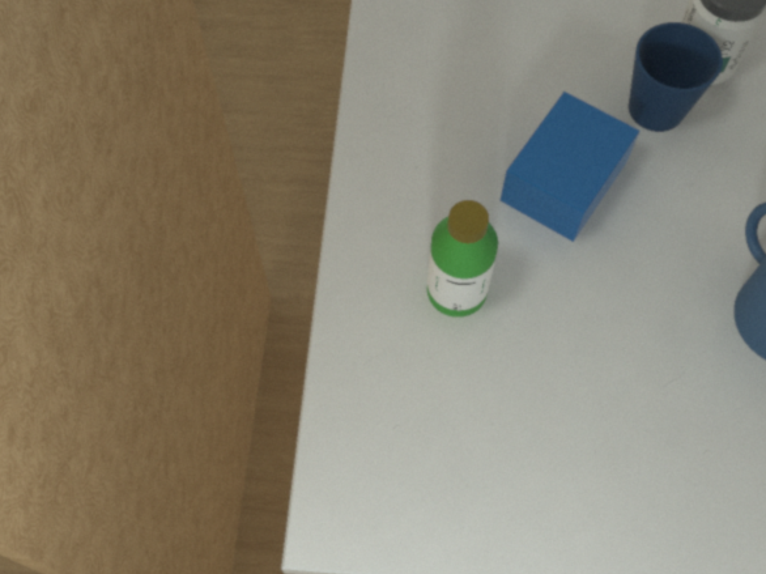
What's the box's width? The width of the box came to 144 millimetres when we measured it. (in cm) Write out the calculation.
Real span = 14.4 cm (your figure)
Answer: 14.4 cm
